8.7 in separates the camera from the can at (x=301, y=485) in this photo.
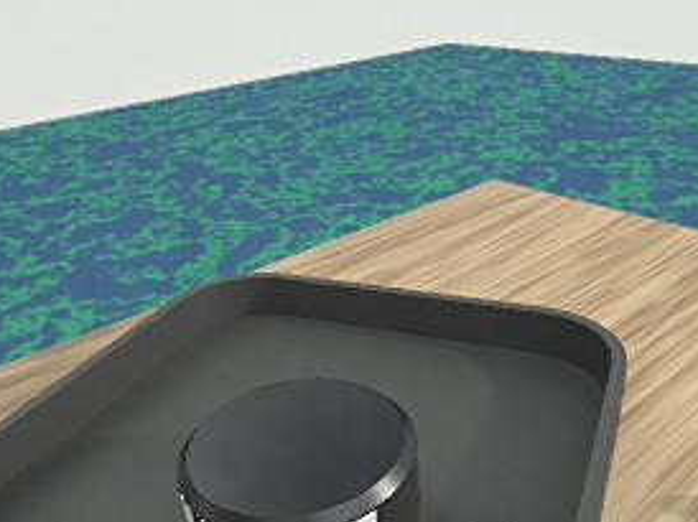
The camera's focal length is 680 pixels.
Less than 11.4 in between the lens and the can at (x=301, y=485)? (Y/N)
Y
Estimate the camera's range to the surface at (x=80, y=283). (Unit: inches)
Roughly 85.1 in
